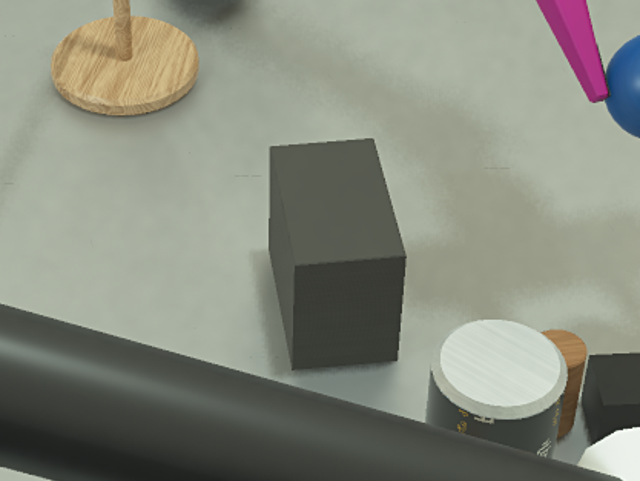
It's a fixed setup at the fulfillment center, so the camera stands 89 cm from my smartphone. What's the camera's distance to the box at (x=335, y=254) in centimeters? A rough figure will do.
97 cm
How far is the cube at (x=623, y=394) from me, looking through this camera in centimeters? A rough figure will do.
96 cm
